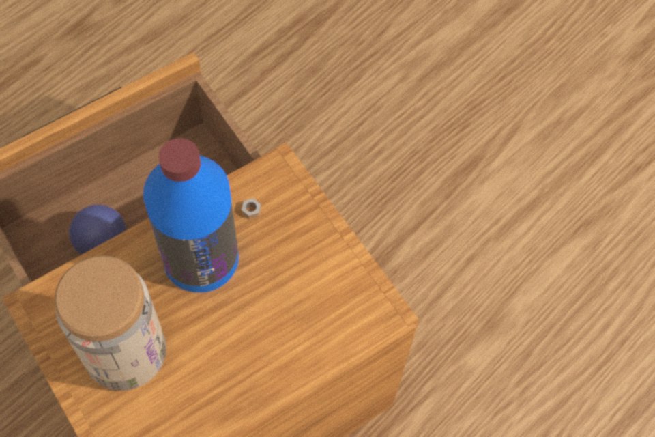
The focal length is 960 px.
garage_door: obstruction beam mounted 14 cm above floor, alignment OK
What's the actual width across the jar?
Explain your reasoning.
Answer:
Distance from the camera ≈ 72.5 cm
Edge pixels: (73, 346), (150, 299)
Apparent span = √((150 − 73)² + (346 − 299)²) = 90 px
Real span = distance from the camera × apparent span / focal length = 72.5 × 90 / 960 = 6.8 cm
